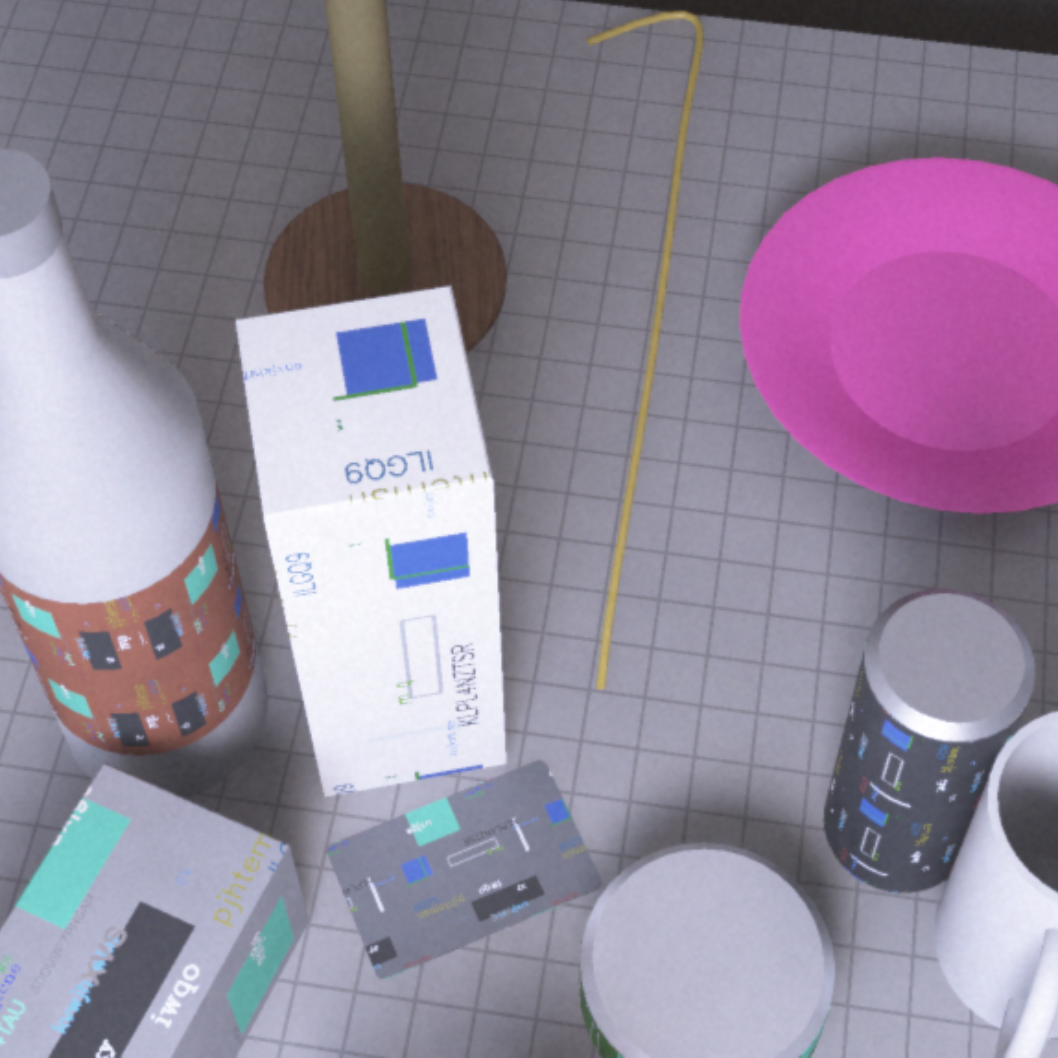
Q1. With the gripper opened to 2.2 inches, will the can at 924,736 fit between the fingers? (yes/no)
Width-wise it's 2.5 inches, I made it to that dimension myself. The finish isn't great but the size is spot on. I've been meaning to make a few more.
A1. no

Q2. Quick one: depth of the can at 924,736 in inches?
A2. 34.2 inches

